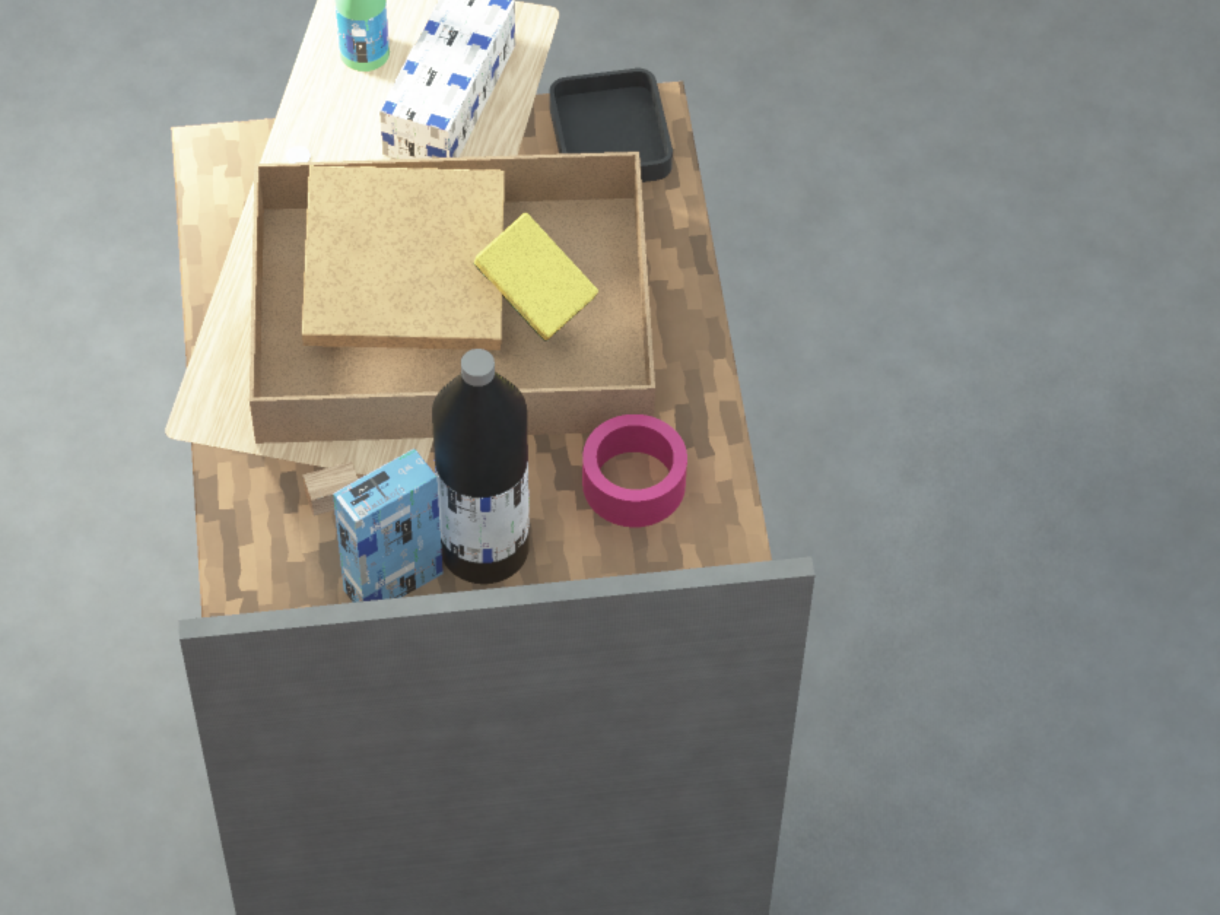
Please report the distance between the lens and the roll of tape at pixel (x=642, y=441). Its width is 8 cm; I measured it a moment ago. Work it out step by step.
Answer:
Actual size = 8.0 cm (your figure)
Edges: (583, 471), (685, 471)
Apparent size = 685 - 583 = 102 px
Focal length ≈ 3030 px
Depth = focal length × actual size / apparent size = 3030 × 8.0 / 102 = 237.6 cm
